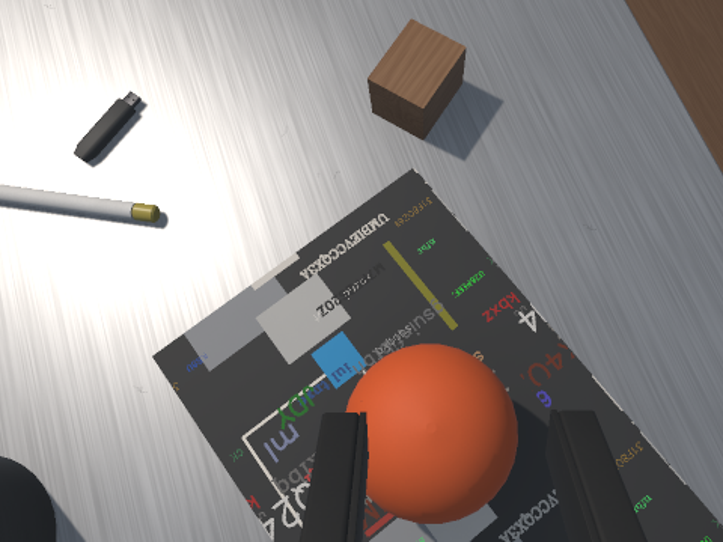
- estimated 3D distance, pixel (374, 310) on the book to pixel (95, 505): 156mm
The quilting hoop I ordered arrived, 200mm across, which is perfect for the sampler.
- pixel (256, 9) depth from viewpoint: 361mm
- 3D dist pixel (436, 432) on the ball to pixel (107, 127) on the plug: 247mm
